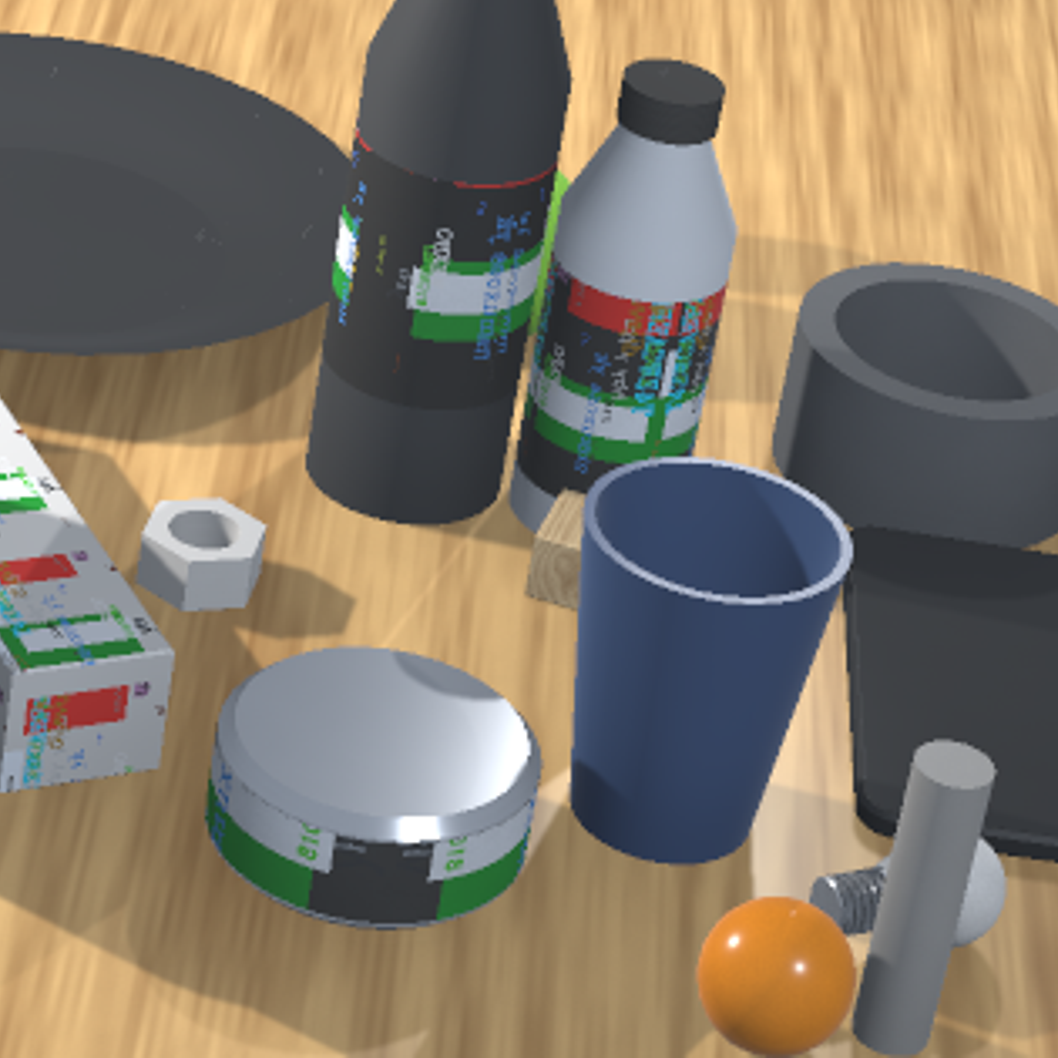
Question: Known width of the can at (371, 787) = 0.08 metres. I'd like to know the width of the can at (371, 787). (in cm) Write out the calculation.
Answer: Actual size = 8.0 cm, as given
So the width is 8.0 cm.
